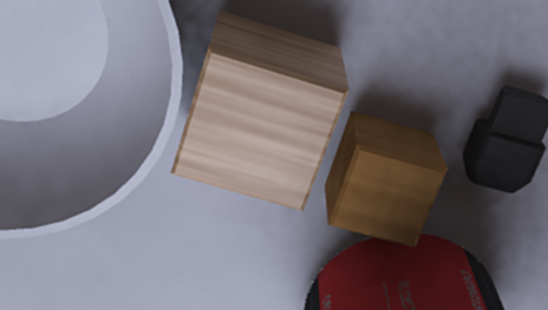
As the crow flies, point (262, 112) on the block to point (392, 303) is 7 centimetres.
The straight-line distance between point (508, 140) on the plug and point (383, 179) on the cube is 5 centimetres.
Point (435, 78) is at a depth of 27 centimetres.
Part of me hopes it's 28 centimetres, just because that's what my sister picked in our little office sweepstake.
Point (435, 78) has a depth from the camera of 27 centimetres.
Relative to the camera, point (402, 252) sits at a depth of 28 centimetres.
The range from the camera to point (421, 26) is 26 centimetres.
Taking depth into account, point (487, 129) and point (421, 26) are 4 centimetres apart.
